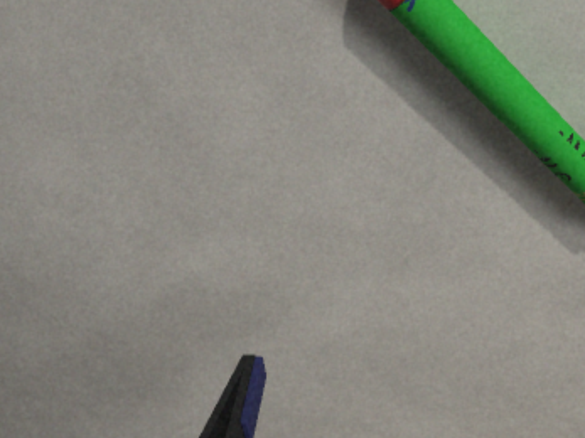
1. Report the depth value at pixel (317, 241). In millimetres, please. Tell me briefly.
About 236mm from the camera.
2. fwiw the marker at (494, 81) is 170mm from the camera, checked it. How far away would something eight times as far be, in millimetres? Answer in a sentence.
Going by the figure you gave, it's 1360mm.
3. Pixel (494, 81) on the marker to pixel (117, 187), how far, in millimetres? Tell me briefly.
Straight line: 148mm.
